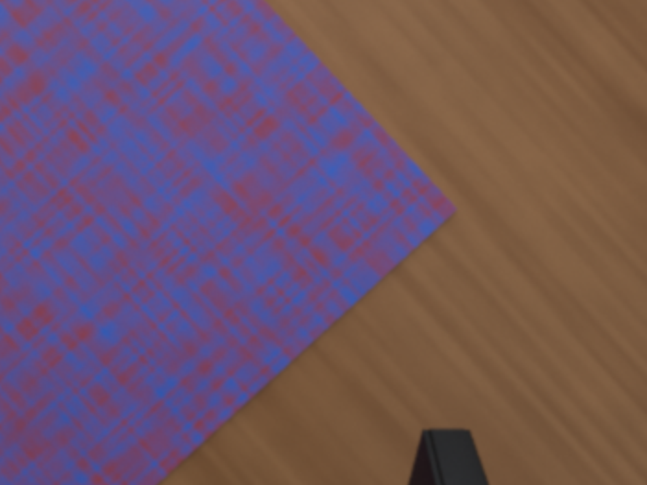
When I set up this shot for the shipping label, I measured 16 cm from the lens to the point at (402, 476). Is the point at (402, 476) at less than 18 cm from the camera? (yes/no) Yes.
